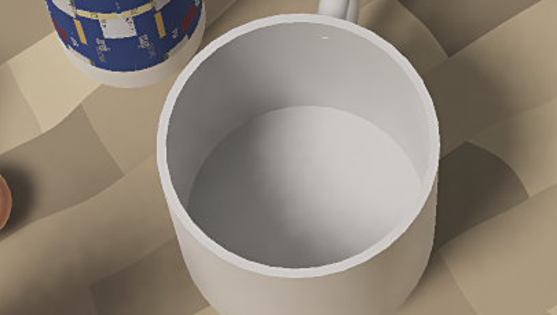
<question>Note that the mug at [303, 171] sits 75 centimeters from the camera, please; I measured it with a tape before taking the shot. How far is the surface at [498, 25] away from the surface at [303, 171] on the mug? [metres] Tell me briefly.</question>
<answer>0.091m</answer>
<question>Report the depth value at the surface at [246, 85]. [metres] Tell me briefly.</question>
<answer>0.73m.</answer>
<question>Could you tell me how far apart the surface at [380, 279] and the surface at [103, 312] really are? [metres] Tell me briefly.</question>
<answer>I get 0.107m.</answer>
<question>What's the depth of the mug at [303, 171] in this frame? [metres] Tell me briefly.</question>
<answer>I'll go with the given 0.75m.</answer>
